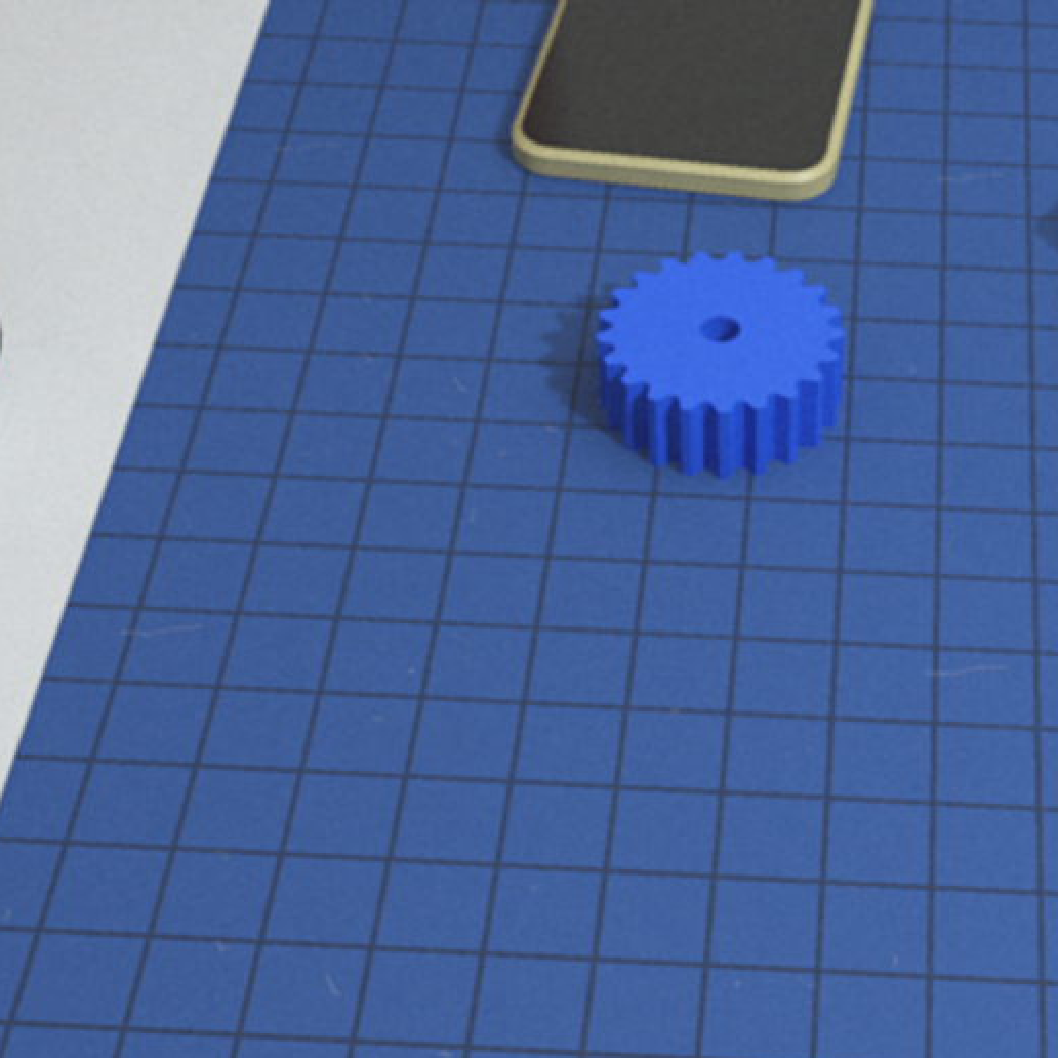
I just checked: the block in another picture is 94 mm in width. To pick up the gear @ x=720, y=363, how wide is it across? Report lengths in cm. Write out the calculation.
Depth ≈ 54.4 cm
Edges: (599, 365), (841, 365)
Apparent size = 841 − 599 = 242 px
Focal length ≈ 2610 px
Actual size = depth × apparent size / focal length = 54.4 × 242 / 2610 = 5.0 cm
